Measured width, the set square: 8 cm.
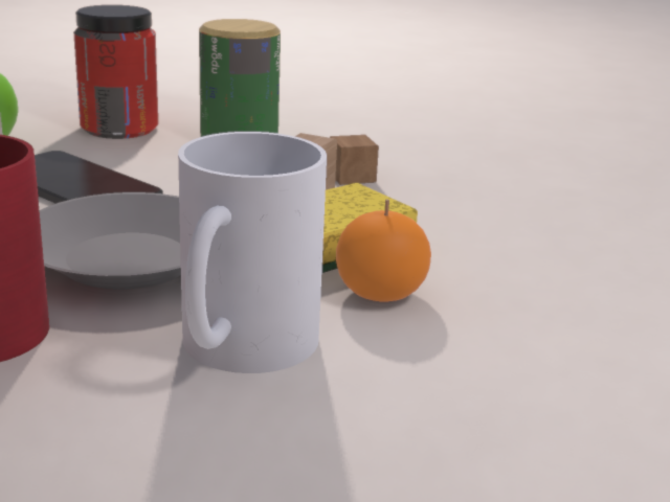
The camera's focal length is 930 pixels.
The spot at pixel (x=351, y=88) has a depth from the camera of 110 cm.
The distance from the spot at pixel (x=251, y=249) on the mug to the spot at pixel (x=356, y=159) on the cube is 32 cm.
